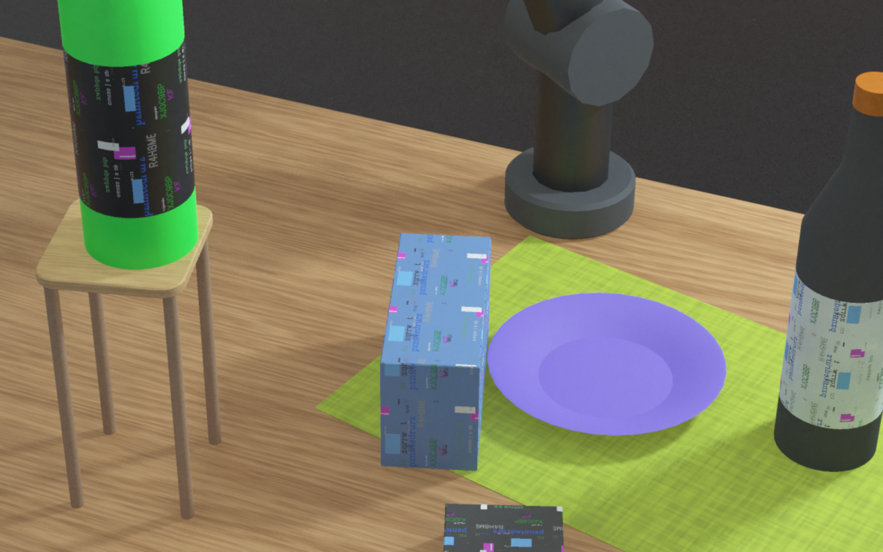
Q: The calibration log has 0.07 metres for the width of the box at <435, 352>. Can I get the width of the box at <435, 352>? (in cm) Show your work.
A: Real size = 7.0 cm (given)
No estimate is needed, so the answer is 7.0 cm.
